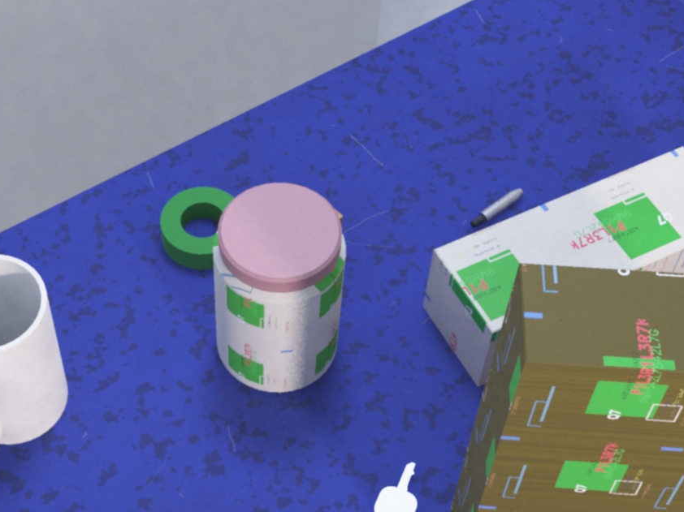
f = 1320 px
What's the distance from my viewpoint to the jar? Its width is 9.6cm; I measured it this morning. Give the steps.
Physical size ~ 9.6 cm (as stated)
Endpoints: (214, 287), (342, 287)
Size in the image = 342 - 214 = 128 px
Depth = focal length * physical size / size in the image = 1320 * 9.6 / 128 = 99.0 cm
